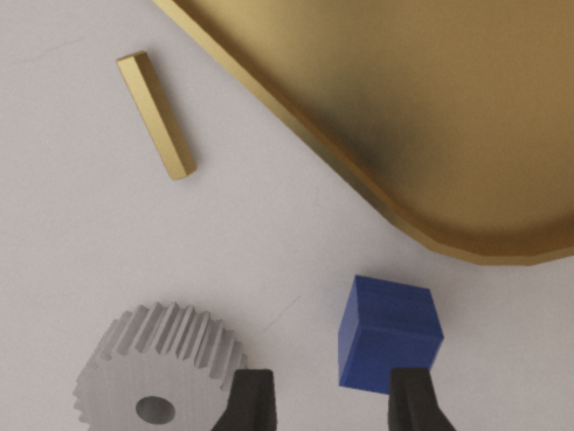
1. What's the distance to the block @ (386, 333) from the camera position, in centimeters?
approximately 12.6 centimetres
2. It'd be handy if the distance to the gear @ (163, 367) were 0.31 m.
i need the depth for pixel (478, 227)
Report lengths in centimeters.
approximately 13.2 centimetres
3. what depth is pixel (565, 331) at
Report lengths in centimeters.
approximately 15 centimetres
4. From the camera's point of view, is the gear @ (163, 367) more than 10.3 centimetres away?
yep
